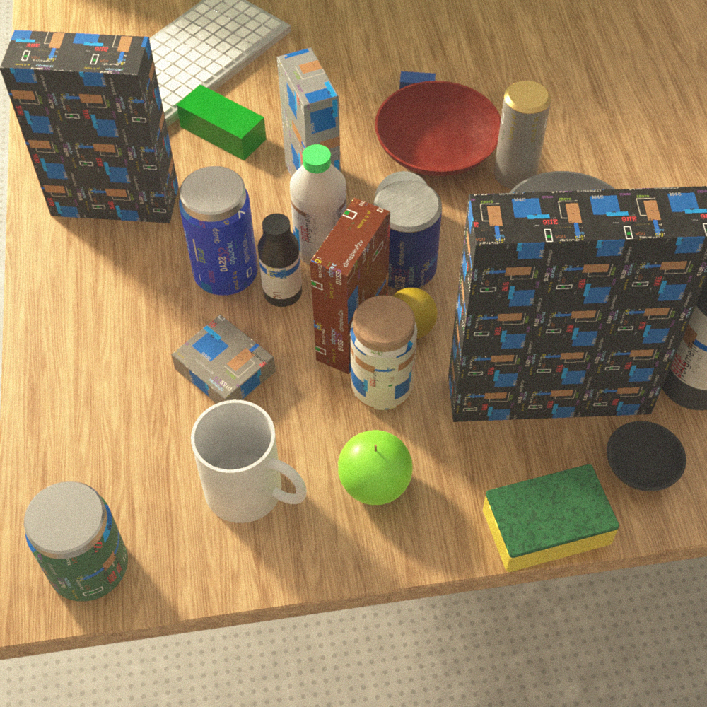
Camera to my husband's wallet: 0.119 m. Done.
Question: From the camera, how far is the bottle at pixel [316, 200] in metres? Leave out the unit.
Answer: 1.214

